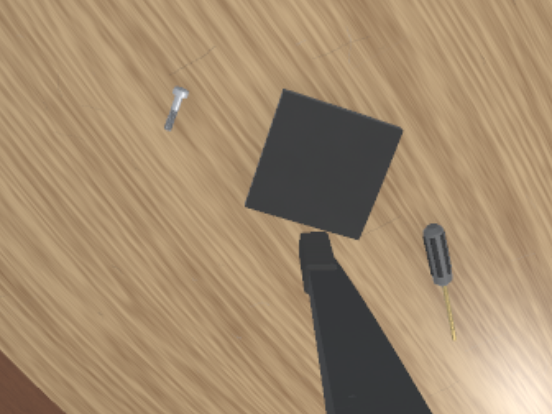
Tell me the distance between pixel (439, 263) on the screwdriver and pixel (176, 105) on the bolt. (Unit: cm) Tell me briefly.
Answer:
Roughly 20 cm.
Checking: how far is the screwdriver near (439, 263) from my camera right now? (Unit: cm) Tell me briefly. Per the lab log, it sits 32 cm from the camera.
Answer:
32 cm from the camera.
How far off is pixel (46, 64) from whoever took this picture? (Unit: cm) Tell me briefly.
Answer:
The depth is 28 cm.
